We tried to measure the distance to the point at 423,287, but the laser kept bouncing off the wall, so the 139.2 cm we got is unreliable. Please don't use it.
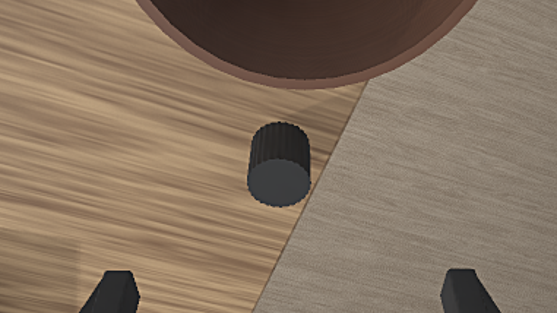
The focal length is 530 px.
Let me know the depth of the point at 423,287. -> Approximately 161.6 cm
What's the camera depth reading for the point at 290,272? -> Approximately 159.2 cm
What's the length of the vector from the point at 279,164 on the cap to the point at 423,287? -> Approximately 150.5 cm
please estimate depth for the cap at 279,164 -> Approximately 23.3 cm
